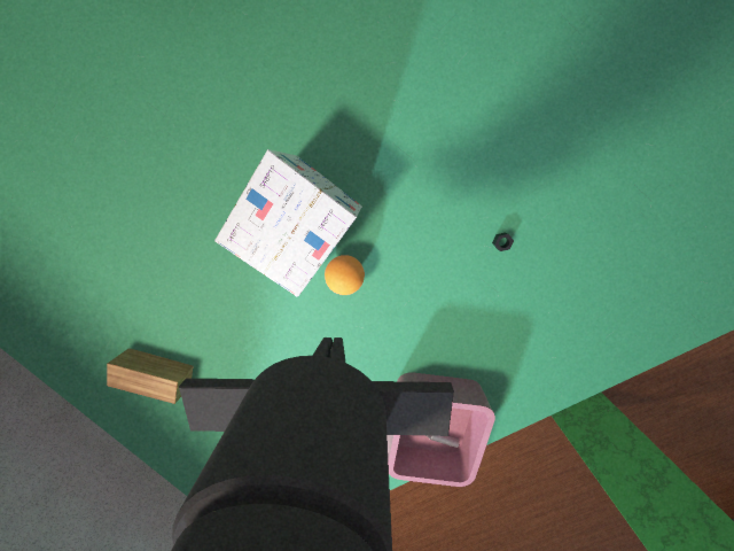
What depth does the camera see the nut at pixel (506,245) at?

29.5 cm

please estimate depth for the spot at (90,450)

45.3 cm

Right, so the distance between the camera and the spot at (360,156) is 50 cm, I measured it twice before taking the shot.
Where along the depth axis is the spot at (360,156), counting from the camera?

50 cm

